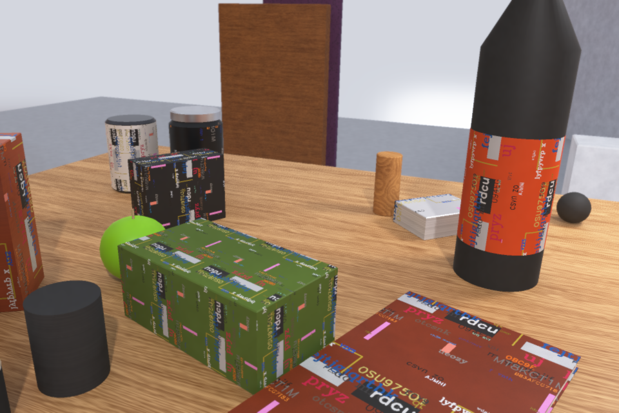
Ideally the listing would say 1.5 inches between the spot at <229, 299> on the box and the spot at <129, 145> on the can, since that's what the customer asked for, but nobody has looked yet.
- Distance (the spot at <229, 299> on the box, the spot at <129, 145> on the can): 19 inches
